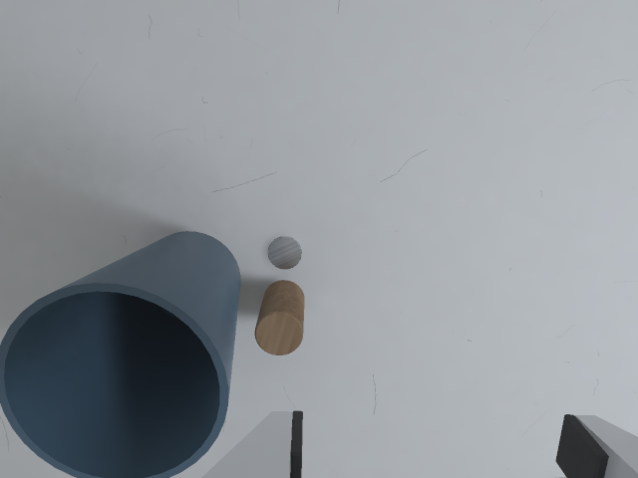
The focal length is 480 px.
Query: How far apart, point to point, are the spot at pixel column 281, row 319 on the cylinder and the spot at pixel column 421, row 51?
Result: 154 millimeters.
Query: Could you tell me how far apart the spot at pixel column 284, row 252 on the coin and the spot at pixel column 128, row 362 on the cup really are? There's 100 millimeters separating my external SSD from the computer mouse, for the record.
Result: 98 millimeters.
